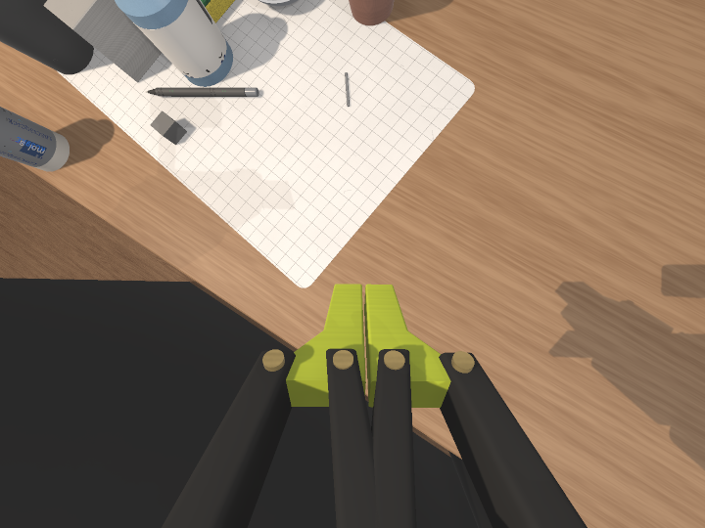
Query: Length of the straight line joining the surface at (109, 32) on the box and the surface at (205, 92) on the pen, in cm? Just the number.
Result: 10.1
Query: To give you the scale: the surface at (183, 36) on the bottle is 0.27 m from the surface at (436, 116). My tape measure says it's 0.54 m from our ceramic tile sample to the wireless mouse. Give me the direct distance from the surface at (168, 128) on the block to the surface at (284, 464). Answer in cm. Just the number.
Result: 59.3
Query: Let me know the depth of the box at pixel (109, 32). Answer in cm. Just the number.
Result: 31.4
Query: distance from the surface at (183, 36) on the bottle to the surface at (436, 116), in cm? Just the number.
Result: 27
